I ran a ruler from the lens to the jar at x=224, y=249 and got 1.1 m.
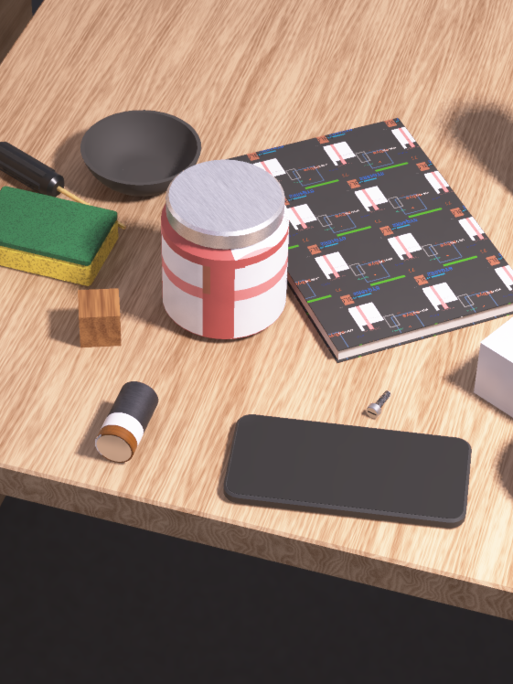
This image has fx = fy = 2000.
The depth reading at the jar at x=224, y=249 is 1.1 m.
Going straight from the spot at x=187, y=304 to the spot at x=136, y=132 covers 0.2 m.
